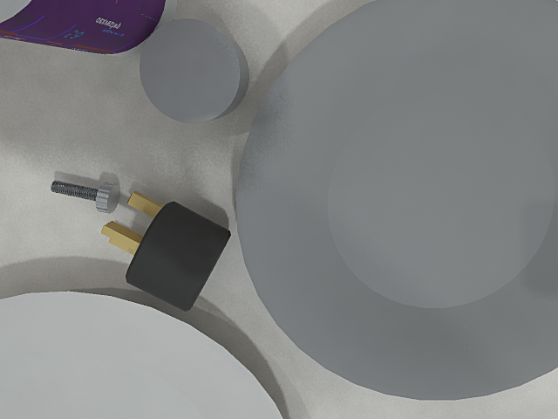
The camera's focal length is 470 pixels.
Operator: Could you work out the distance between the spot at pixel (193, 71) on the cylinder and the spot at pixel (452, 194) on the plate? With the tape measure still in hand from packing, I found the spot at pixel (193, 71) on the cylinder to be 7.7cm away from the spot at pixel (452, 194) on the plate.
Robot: 7.7cm.
